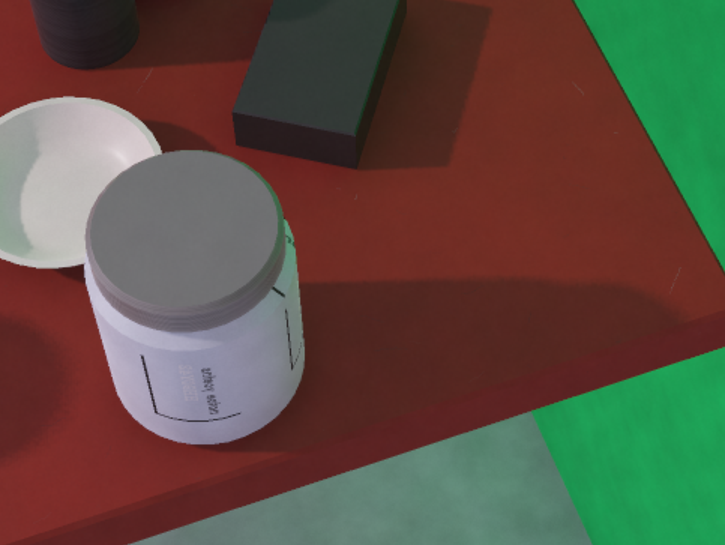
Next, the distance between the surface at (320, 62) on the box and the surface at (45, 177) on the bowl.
Close to 12.1 cm.
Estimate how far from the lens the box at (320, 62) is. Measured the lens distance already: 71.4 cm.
The answer is 71.4 cm.
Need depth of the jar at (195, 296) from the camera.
It's 57.2 cm away.
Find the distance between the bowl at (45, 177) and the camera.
The camera is 71 cm from the bowl at (45, 177).
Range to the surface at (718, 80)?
The depth is 89.4 cm.
